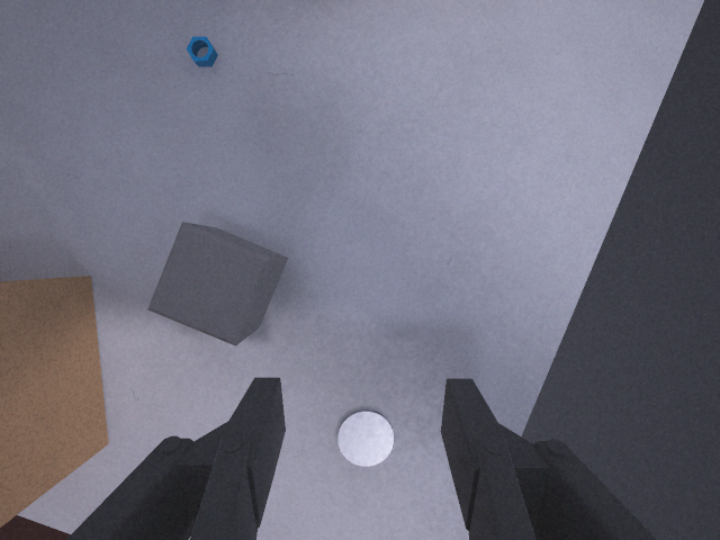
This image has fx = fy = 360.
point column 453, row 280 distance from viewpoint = 15.6 cm
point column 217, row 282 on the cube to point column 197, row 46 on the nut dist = 10.2 cm
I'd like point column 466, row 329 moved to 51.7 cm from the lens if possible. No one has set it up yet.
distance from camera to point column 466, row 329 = 15.7 cm
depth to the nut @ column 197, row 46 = 14.8 cm
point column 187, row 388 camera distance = 15.8 cm
